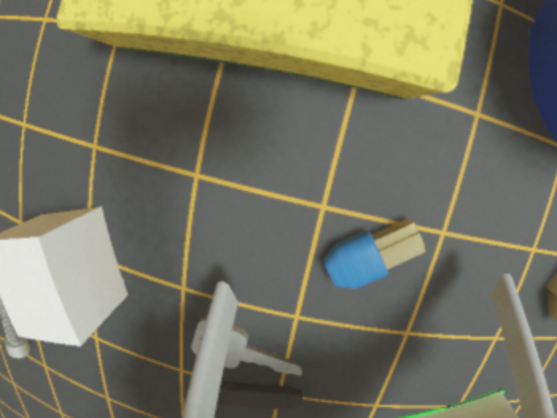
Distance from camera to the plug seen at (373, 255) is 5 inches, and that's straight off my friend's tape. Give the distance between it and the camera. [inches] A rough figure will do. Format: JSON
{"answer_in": 5}

